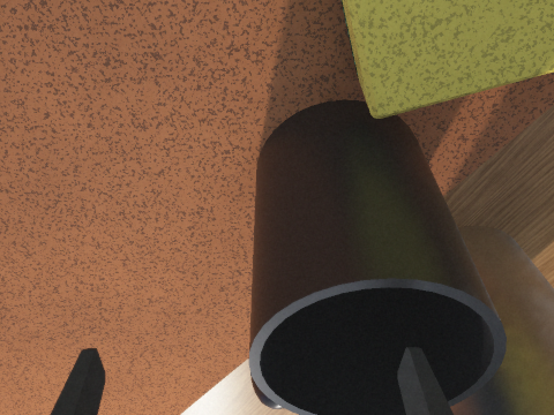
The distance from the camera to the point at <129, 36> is 162 mm.
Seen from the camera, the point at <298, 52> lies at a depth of 167 mm.
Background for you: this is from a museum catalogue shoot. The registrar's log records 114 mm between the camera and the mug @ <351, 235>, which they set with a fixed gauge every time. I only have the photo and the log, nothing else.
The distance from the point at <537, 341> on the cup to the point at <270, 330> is 92 mm.
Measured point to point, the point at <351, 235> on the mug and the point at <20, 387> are 266 mm apart.
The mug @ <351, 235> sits 114 mm from the camera.
